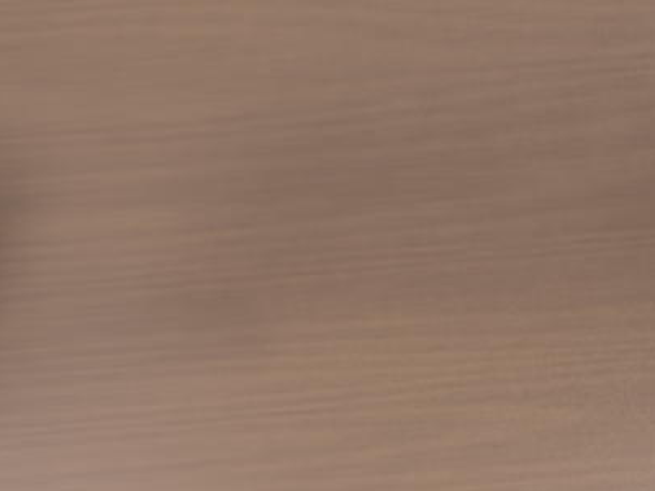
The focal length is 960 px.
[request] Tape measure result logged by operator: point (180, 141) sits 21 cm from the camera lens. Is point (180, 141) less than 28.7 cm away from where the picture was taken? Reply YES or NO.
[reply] YES
